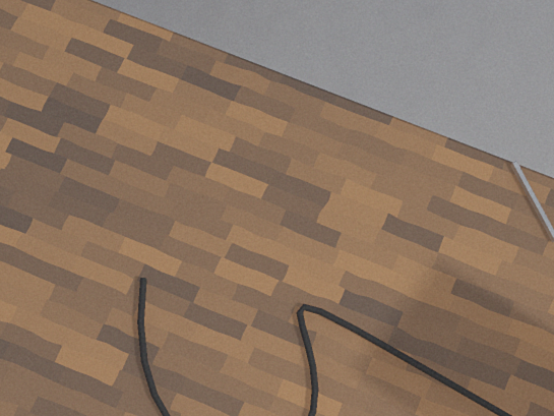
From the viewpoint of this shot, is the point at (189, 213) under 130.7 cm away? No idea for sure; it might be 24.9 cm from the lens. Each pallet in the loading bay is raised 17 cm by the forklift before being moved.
Yes.
